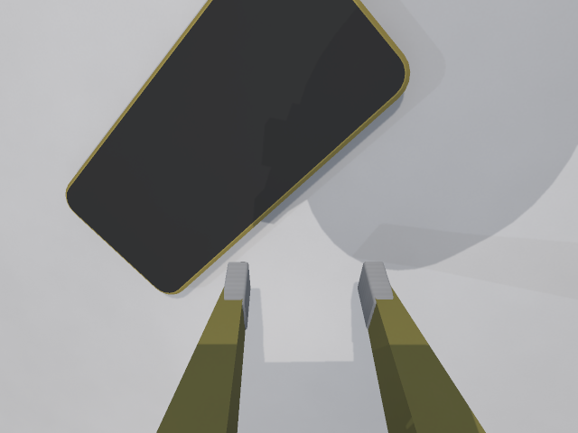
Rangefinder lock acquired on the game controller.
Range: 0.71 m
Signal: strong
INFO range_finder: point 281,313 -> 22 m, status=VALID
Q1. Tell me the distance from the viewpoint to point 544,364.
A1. 0.15 m

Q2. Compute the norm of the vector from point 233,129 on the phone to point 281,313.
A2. 0.09 m

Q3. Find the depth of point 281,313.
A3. That 22 m doesn't fit this picture. I'd estimate 0.17 m.

